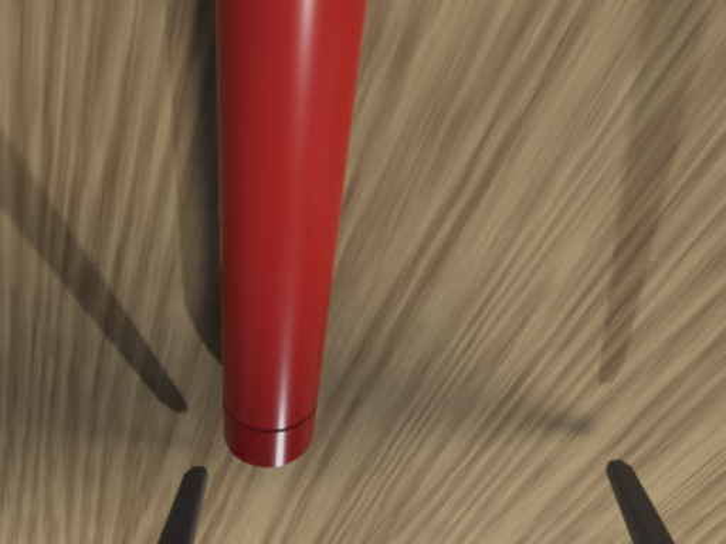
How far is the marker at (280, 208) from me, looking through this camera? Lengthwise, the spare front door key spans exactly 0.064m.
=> 0.079m, roughly.
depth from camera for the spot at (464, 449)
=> I'd say 0.141m.
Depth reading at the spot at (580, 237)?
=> It's roughly 0.105m from the lens.
